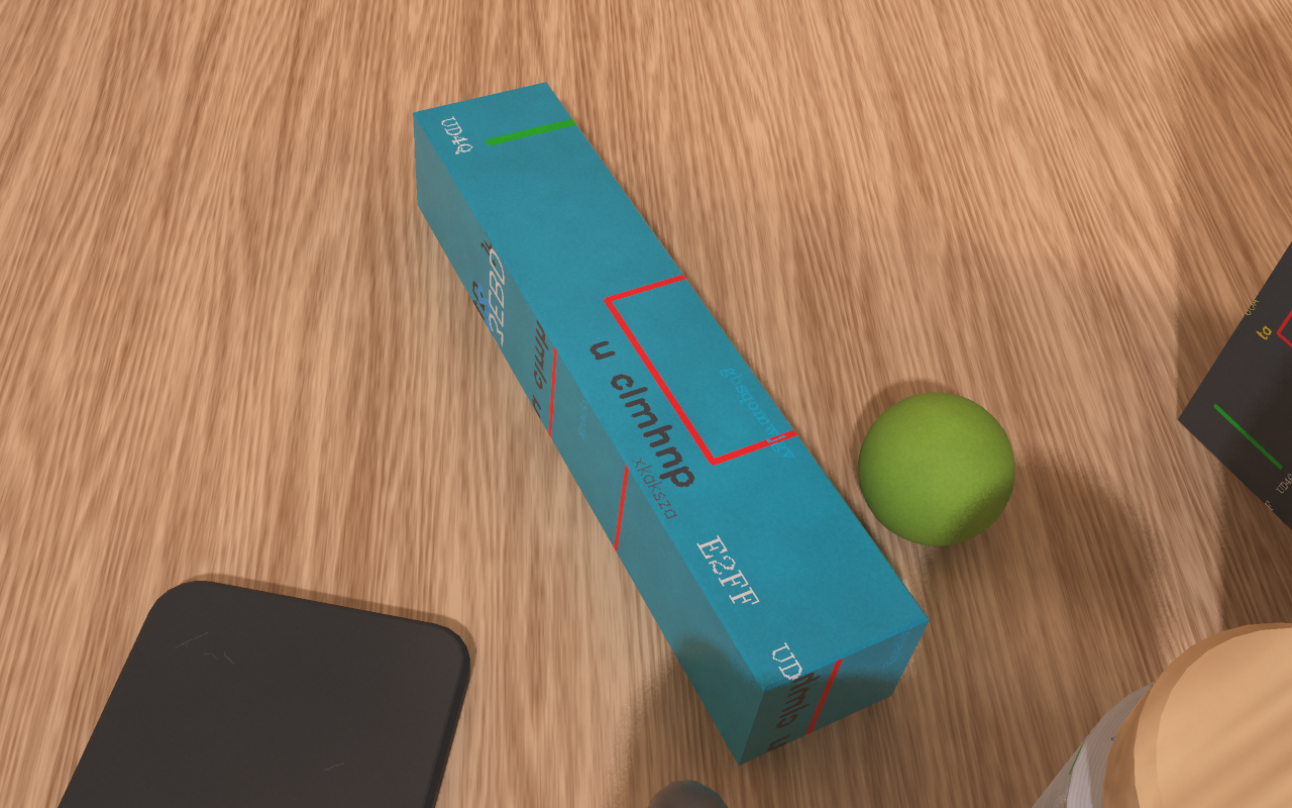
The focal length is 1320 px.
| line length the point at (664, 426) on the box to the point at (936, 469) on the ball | 7 centimetres |
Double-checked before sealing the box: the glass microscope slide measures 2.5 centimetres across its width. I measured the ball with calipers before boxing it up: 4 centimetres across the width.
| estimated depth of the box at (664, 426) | 33 centimetres |
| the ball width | 4 centimetres |
